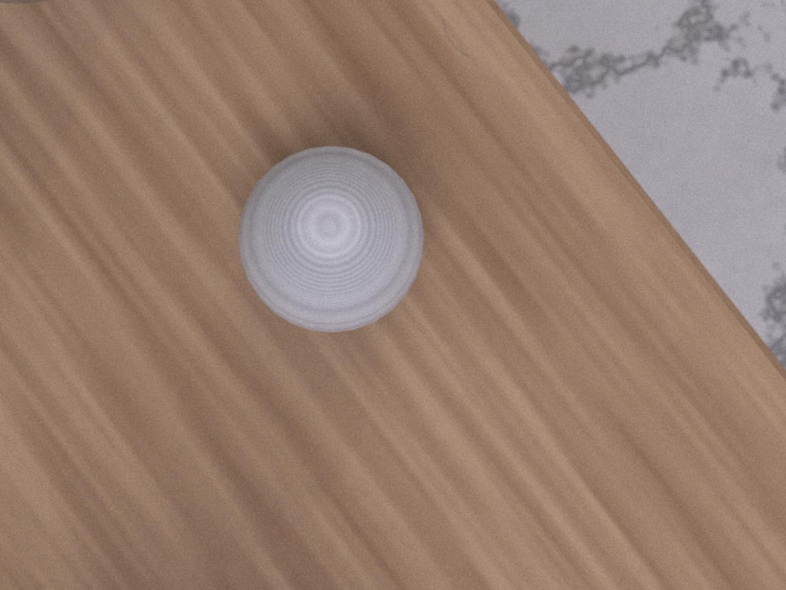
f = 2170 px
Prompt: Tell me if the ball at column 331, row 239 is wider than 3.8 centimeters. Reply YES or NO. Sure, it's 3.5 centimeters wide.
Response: NO

